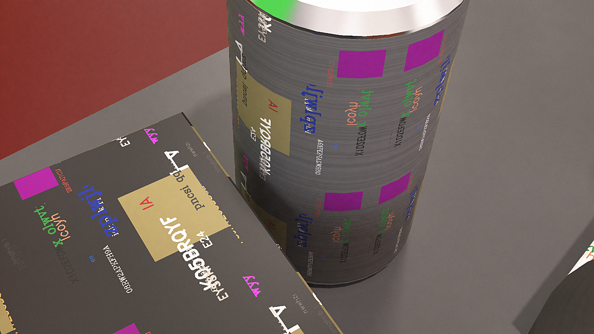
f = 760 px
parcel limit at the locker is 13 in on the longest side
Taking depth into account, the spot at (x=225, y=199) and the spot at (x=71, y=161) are 1.7 in apart.
